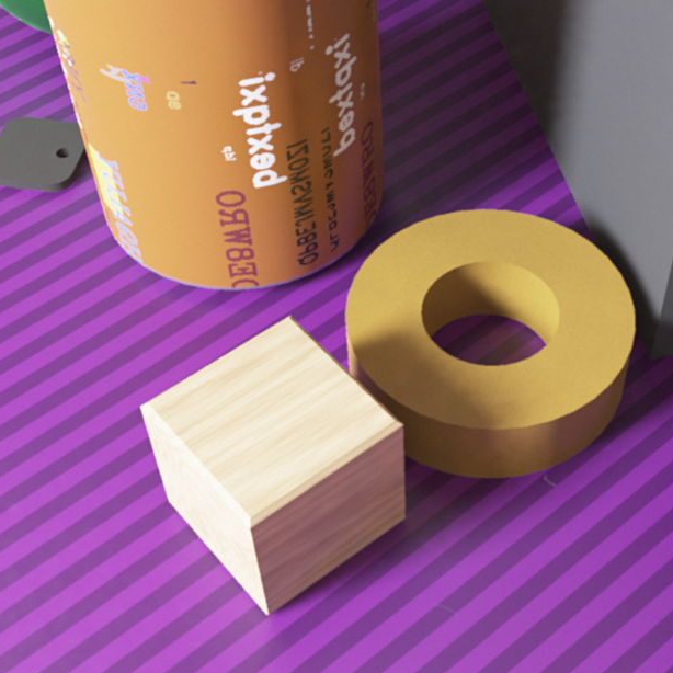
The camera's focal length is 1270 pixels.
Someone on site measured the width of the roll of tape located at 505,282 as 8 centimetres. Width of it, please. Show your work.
True size ≈ 8.0 cm (given)
There's nothing to calculate: the width is 8.0 cm.
